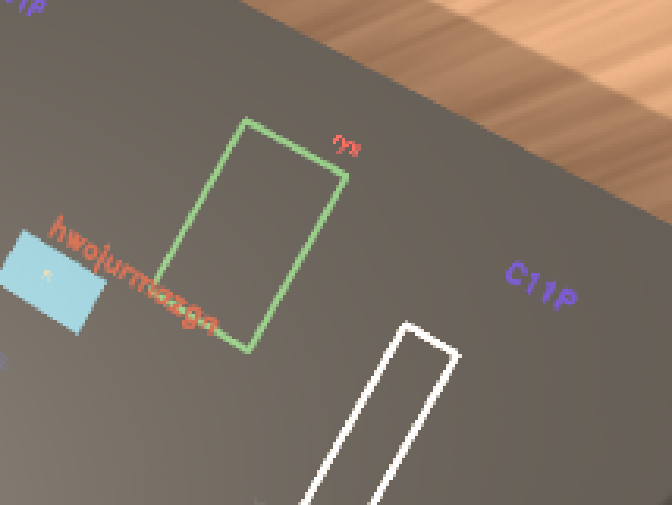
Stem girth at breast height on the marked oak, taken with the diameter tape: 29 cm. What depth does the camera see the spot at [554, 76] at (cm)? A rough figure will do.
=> 16
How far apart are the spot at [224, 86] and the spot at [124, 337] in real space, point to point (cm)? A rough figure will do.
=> 4
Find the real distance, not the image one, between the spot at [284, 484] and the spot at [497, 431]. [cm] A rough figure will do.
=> 3
